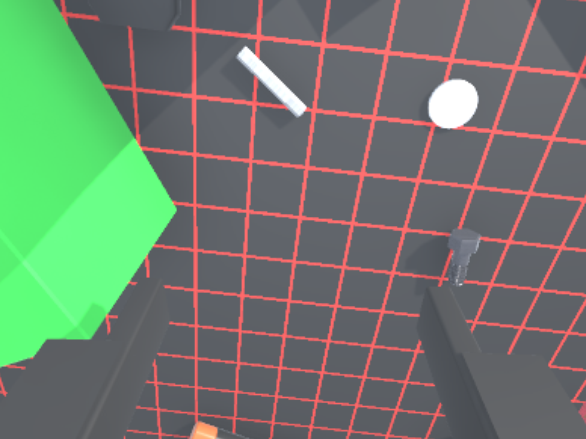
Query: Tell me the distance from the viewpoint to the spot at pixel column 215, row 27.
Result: 16.5 cm.
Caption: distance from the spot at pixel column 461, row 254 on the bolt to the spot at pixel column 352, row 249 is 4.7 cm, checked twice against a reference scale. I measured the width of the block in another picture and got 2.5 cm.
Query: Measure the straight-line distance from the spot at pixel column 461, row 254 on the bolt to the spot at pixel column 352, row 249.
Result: 4.7 cm.
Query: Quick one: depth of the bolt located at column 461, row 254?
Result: 18 cm.
